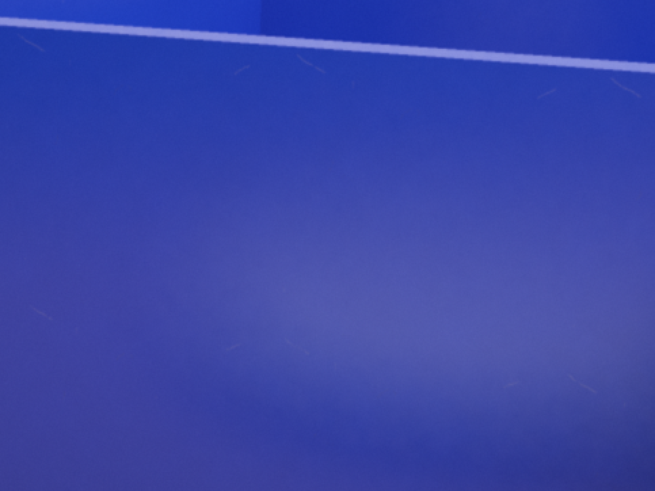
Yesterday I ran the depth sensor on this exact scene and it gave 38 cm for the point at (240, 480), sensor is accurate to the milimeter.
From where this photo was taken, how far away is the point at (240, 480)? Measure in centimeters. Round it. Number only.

38

